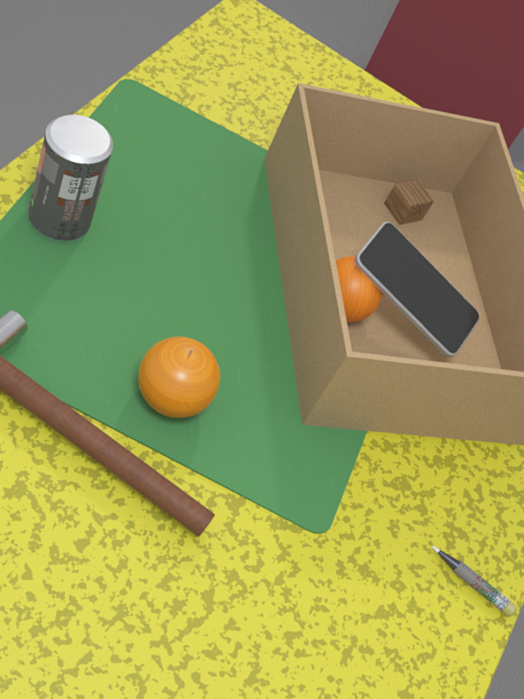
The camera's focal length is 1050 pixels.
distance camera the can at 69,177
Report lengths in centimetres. Approximately 101.8 cm
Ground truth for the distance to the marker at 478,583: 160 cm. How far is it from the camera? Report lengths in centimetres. 160 cm
